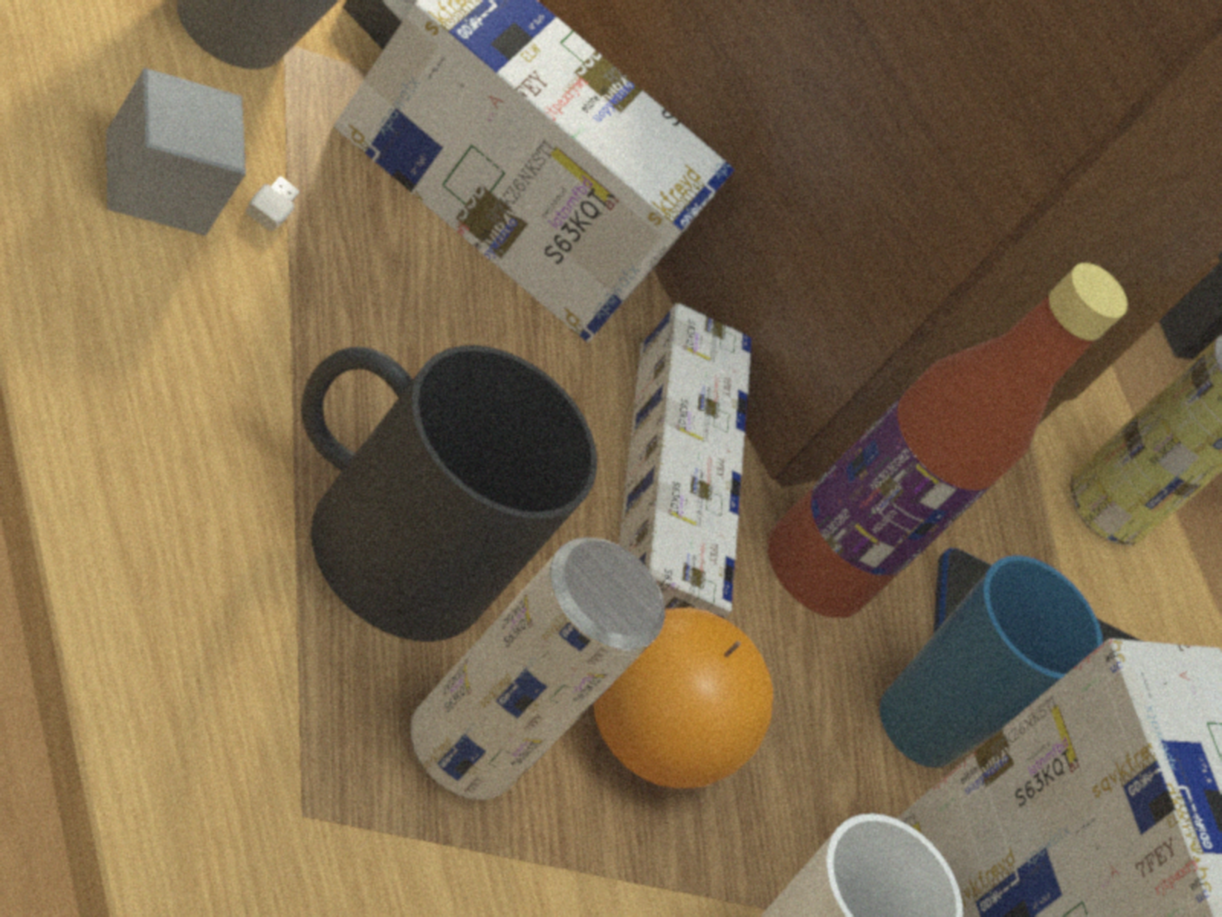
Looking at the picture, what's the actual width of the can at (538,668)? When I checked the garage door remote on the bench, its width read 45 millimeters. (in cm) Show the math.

Depth ~ 117.6 cm
Opposite edges: (490, 625), (581, 713)
Apparent size = sqrt((581 - 490)**2 + (713 - 625)**2) = 127 px
Focal length ~ 2860 px
Physical size = depth * apparent size / focal length = 117.6 * 127 / 2860 = 5.2 cm
